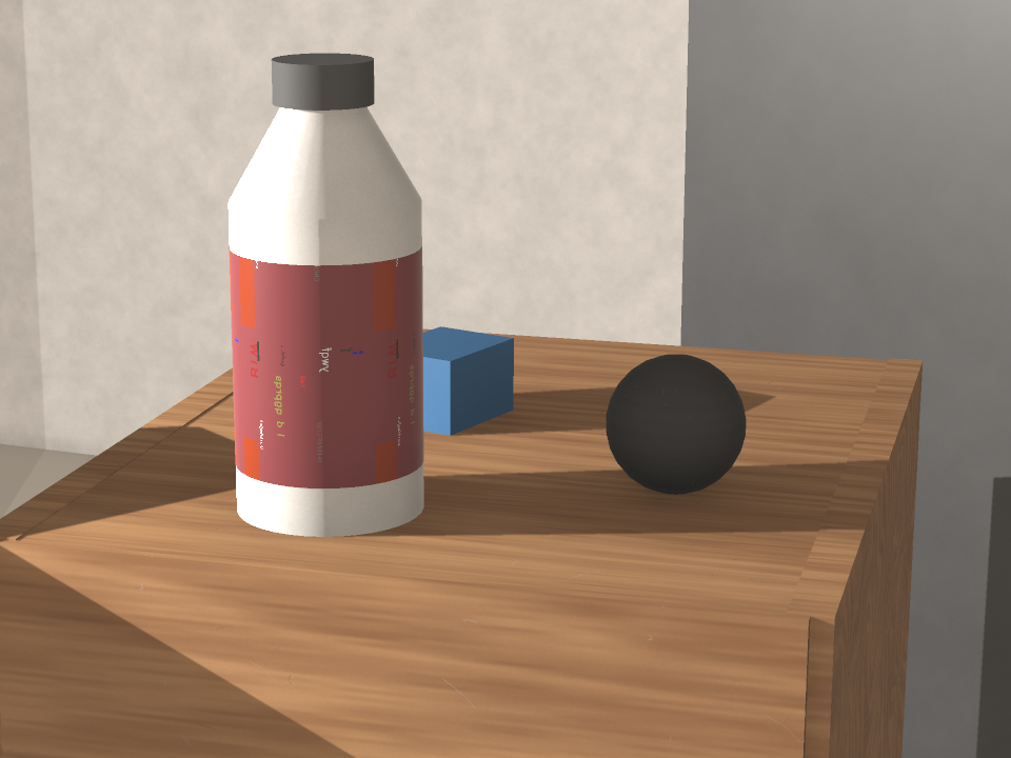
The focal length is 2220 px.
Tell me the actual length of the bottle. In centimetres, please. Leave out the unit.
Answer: 14.2
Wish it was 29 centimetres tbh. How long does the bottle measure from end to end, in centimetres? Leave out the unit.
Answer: 14.2
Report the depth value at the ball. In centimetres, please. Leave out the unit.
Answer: 67.6
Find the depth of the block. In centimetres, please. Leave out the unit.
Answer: 76.5
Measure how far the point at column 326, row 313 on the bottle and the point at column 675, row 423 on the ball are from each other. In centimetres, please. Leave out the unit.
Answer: 11.3
